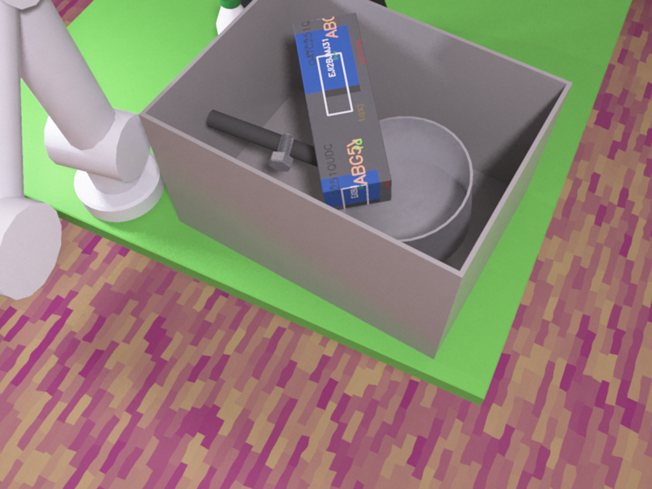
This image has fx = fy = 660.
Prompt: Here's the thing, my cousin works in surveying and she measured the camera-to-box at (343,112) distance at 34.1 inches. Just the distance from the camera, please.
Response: 34.1 inches, as you mentioned.

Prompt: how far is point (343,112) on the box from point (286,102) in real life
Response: 15.3 inches

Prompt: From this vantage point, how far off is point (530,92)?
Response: The depth is 37.3 inches.

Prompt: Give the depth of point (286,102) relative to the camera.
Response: 48.5 inches from the camera.

